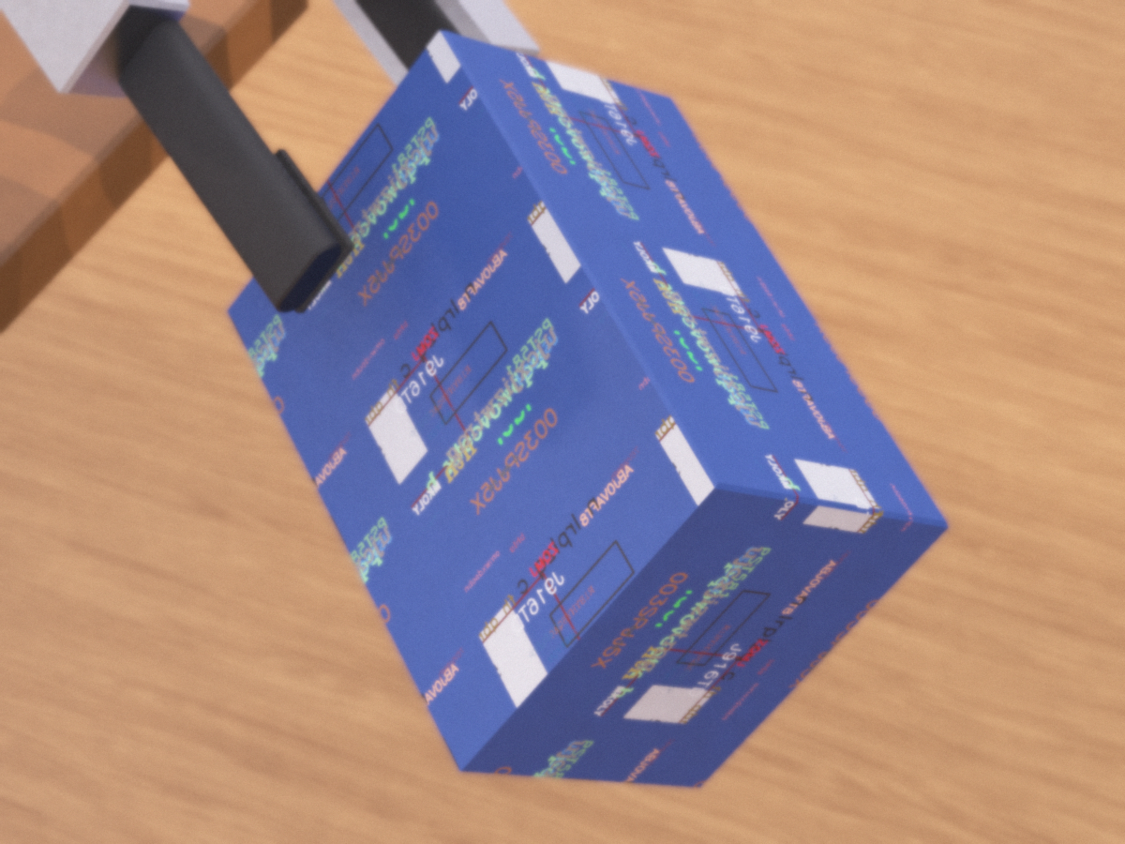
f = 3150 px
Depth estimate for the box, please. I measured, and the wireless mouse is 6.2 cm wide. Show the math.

Physical size ≈ 10.1 cm
Edge pixels: (349, 553), (783, 270)
Apparent size = √((783 - 349)² + (553 - 270)²) = 518 px
Distance from the camera = focal length × physical size / apparent size = 3150 × 10.1 / 518 = 61.4 cm
